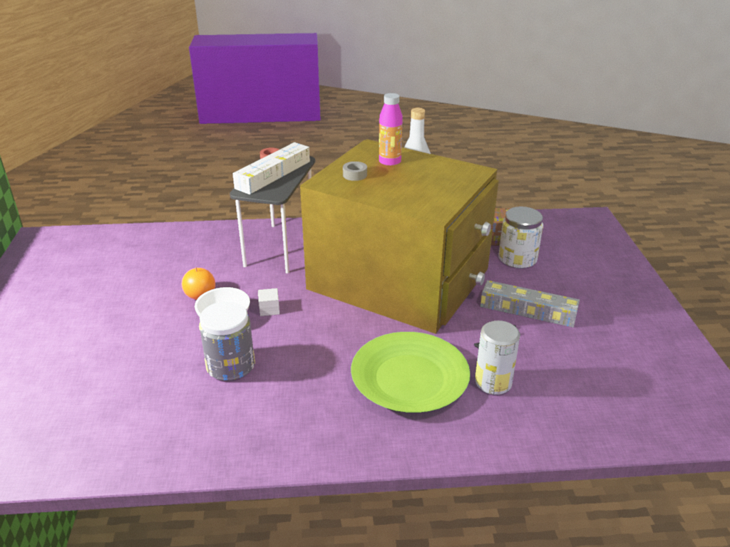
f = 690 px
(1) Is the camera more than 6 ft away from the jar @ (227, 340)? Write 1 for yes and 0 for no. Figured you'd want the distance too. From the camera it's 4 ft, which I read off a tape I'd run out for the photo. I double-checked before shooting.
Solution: 0.
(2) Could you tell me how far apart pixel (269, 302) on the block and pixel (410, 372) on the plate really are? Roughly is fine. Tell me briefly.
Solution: I get 1 ft.
